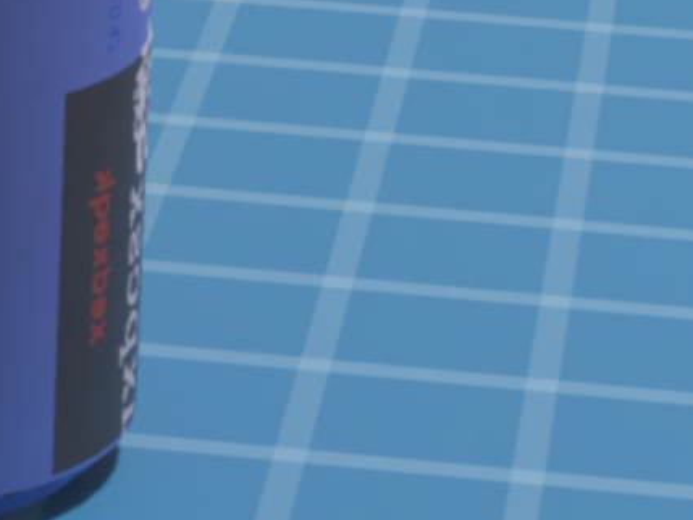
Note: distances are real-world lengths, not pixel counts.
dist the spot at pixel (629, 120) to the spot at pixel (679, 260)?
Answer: 2.3 inches.
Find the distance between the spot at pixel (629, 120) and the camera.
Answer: 28.9 inches.
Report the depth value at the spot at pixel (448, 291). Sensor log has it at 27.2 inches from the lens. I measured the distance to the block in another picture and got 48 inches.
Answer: 27.2 inches.
